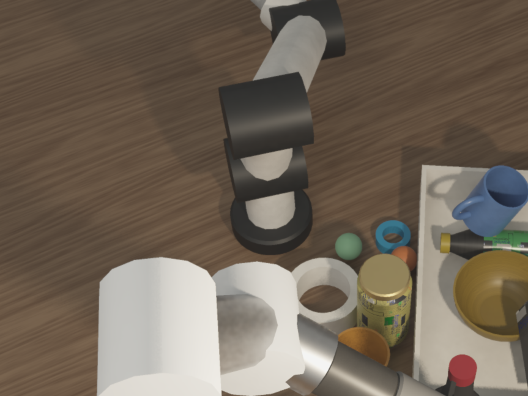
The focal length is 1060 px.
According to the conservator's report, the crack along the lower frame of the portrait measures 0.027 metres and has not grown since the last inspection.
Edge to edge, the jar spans 0.07 metres.
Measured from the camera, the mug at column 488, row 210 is 1.47 metres away.
